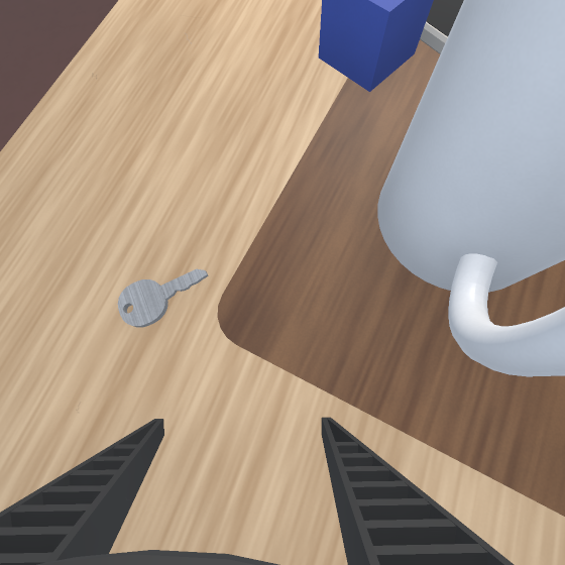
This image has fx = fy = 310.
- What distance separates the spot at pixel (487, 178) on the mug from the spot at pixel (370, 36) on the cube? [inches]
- 4 inches
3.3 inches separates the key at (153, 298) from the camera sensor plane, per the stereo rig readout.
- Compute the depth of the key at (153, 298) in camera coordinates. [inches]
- 3.3 inches
